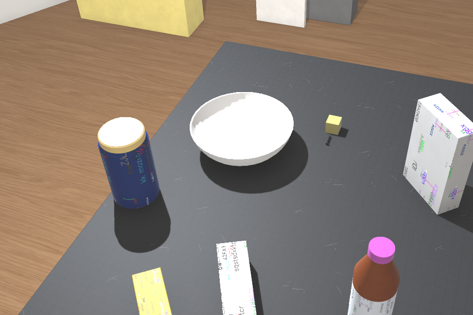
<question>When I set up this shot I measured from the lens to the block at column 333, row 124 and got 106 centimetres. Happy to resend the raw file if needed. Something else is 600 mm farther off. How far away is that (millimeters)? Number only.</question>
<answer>1660</answer>
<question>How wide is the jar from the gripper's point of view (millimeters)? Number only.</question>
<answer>77</answer>
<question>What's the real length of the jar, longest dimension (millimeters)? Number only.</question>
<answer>154</answer>
